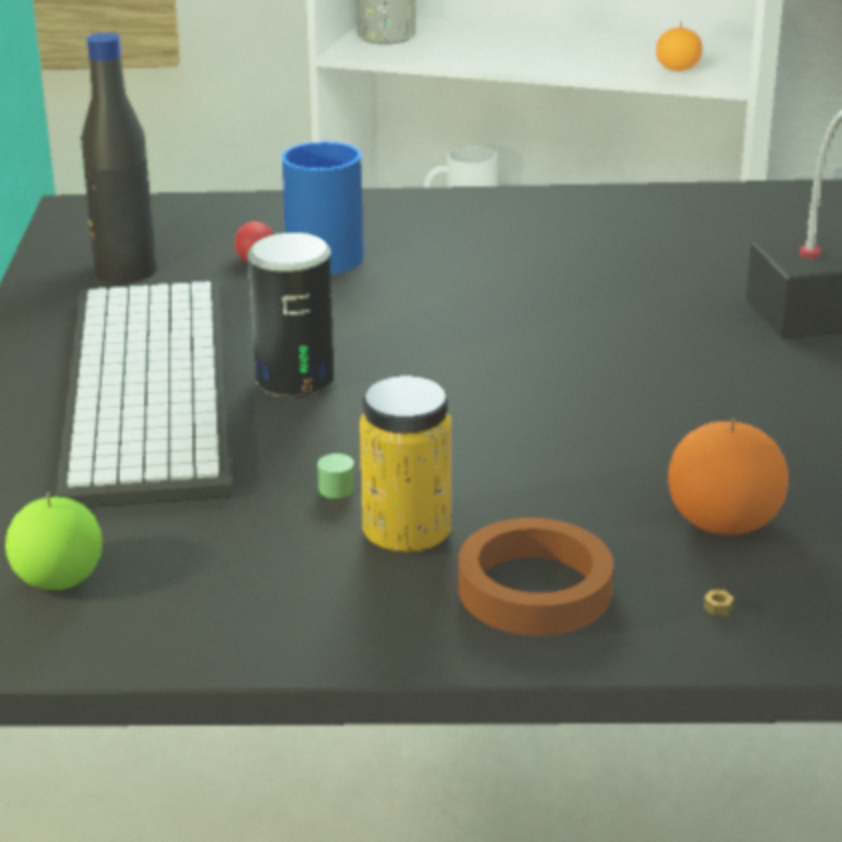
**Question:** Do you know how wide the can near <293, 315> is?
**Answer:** about 2.5 inches

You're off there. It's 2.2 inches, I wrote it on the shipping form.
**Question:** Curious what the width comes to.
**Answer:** 2.2 inches

